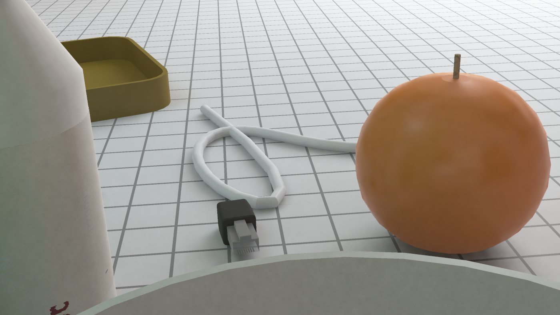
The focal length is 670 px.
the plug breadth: 1.7 cm
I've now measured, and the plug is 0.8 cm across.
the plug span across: 0.8 cm
